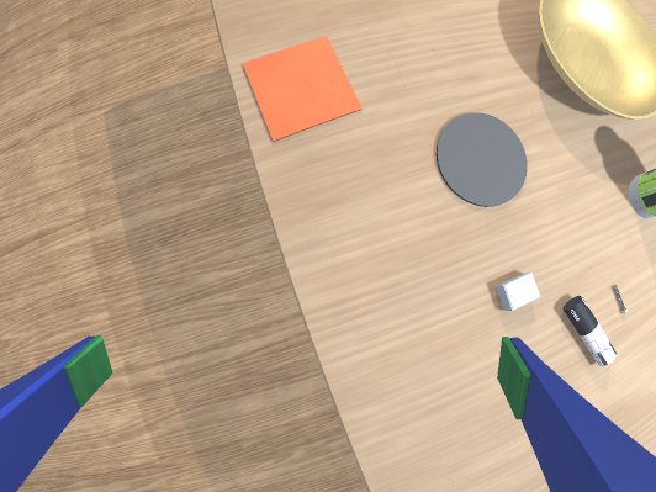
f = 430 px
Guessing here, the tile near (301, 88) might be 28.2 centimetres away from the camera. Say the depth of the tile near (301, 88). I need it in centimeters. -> around 36 centimetres
